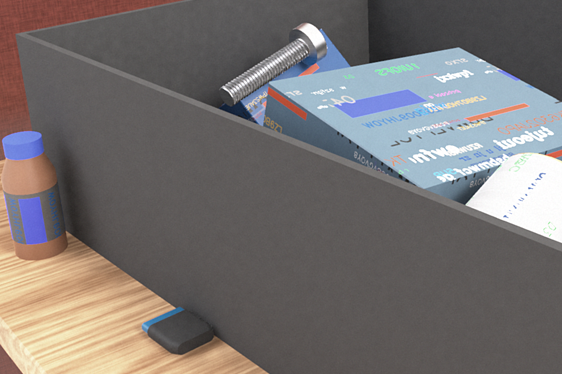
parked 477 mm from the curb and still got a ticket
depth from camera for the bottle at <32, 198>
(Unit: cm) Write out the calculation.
Actual size ≈ 4.2 cm
Edges: (5, 200), (59, 190)
Size in pixels = sqrt((59 - 5)^2 + (200 - 190)^2) = 55 px
Focal length ≈ 910 px
Depth = focal length * actual size / size in pixels = 910 * 4.2 / 55 = 69.5 cm
